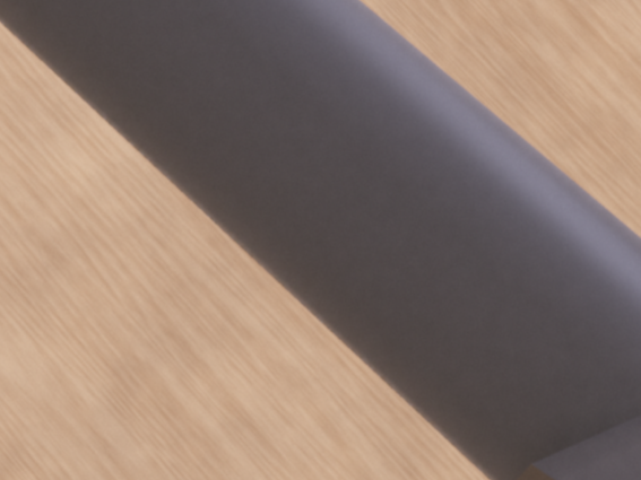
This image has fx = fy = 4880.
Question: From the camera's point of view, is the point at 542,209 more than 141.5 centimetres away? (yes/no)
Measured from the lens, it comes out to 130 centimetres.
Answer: no

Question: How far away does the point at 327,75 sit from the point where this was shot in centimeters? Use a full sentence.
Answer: The distance between the lens and the point at 327,75 is 135 centimetres.

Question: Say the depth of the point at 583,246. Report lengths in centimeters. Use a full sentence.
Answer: The camera is separated from the point at 583,246 by 128.7 centimetres.

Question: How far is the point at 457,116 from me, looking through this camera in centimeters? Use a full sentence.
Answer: Measured from the camera, the point at 457,116 is 133.5 centimetres away.

